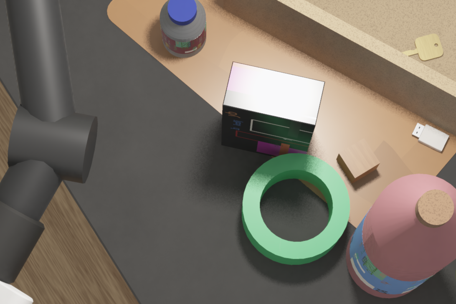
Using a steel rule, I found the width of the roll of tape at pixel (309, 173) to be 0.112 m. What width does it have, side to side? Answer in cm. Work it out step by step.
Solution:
Real size = 11.2 cm (from the question)
There's nothing to calculate: the width is 11.2 cm.
